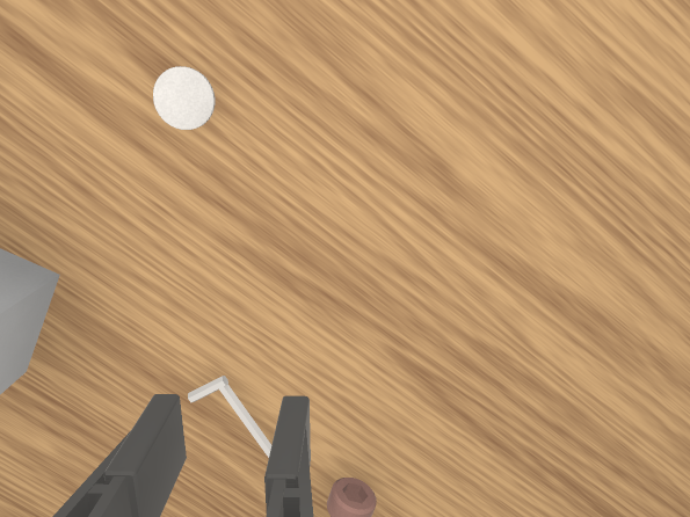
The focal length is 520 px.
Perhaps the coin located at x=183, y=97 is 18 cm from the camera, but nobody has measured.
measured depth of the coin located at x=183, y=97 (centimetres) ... 17
